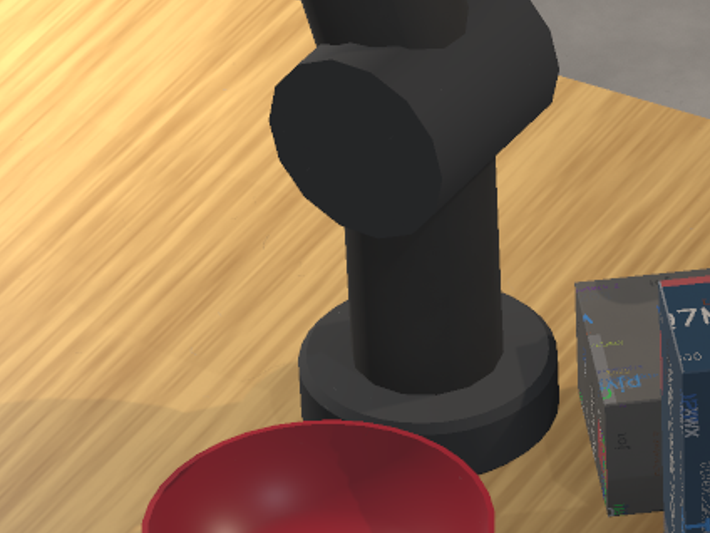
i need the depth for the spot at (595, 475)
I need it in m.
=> 3.06 m
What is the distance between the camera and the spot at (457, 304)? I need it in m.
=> 3.03 m
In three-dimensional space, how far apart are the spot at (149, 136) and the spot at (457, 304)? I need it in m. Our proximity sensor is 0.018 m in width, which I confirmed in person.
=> 0.32 m
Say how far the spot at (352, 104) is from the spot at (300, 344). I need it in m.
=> 0.23 m
